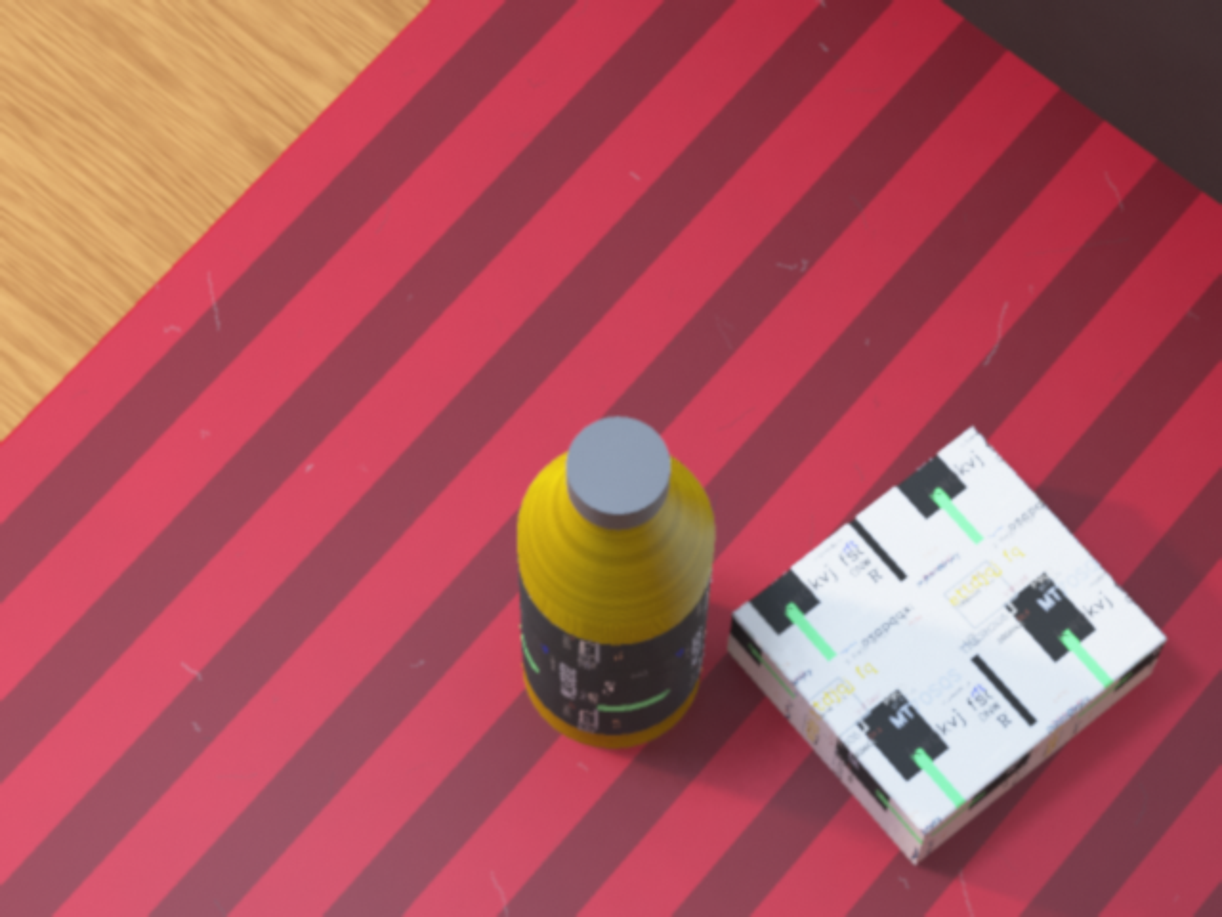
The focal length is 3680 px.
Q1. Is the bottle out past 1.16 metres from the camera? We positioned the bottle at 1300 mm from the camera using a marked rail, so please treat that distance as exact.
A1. yes

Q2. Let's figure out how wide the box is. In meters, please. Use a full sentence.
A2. The box has a width of 0.13 metres.

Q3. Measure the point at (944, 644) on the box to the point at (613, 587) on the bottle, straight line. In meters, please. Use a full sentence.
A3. In the real scene, the point at (944, 644) on the box and the point at (613, 587) on the bottle are separated by 0.178 metres, point to point.

